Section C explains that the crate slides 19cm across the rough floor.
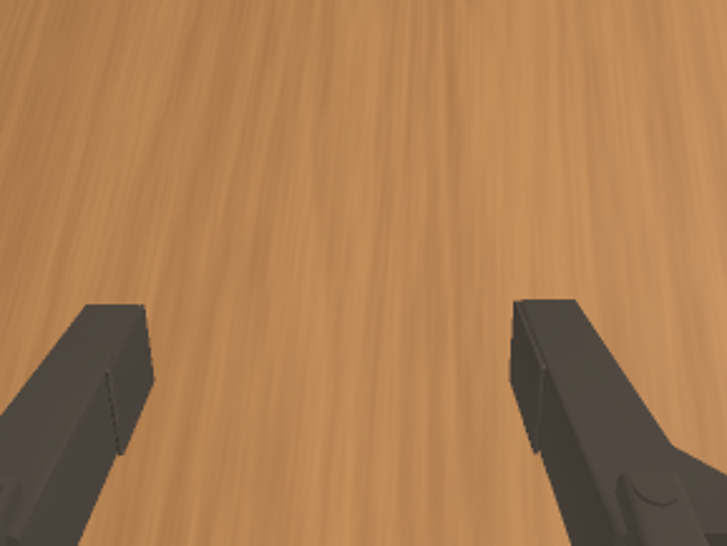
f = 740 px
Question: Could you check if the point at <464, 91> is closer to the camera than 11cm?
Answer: no

